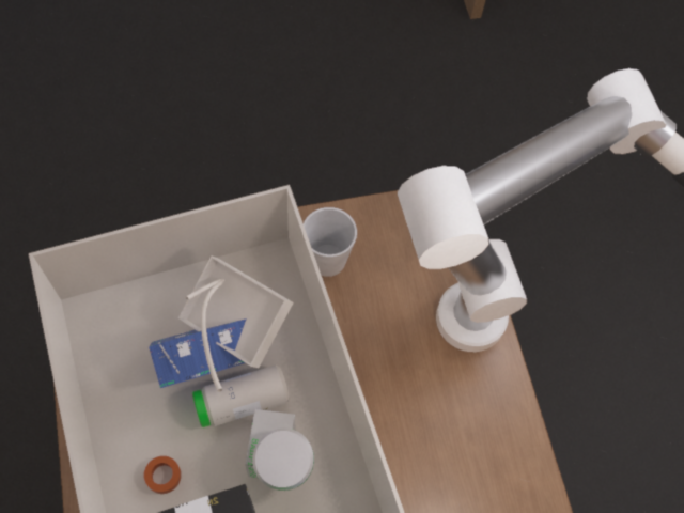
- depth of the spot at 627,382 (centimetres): 218.7
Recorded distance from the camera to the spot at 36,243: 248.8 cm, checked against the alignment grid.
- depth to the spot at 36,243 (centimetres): 248.8
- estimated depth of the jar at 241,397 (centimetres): 143
